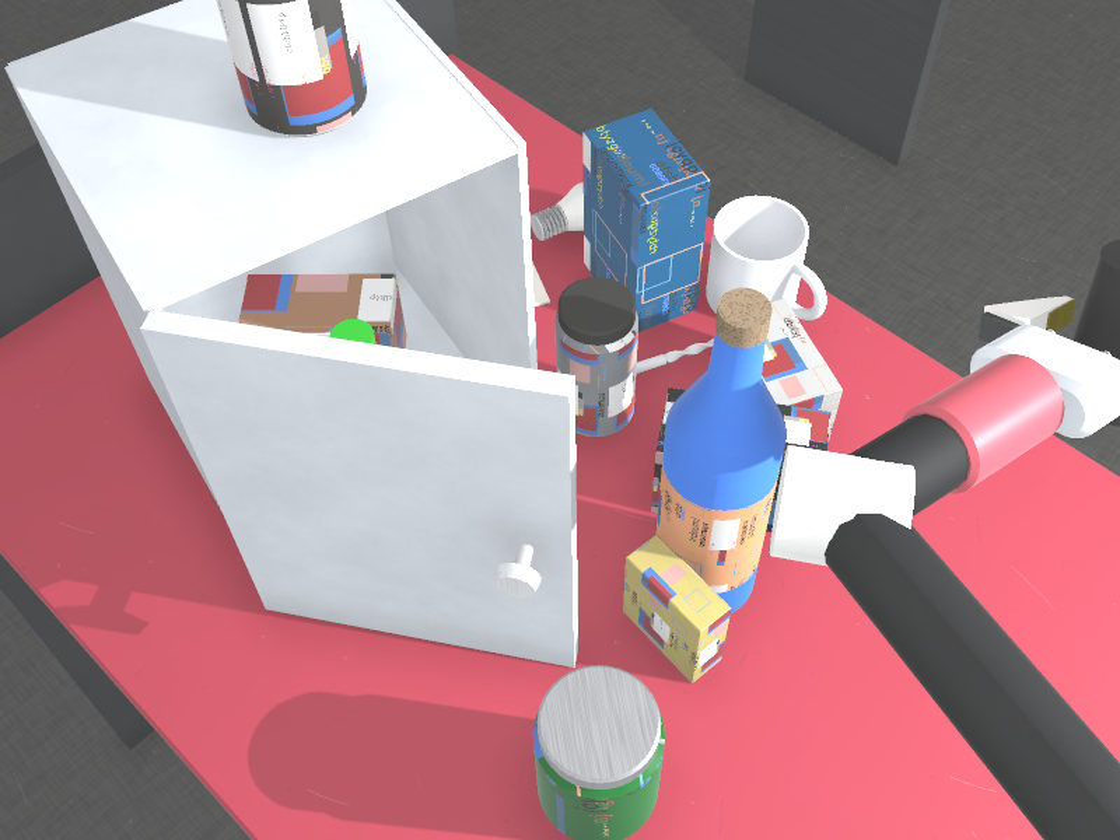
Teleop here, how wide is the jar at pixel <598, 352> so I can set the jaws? 0.06 m
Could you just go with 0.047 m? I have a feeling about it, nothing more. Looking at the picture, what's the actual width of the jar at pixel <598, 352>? 0.06 m
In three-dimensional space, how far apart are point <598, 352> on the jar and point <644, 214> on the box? 0.122 m
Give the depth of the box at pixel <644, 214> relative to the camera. 0.954 m
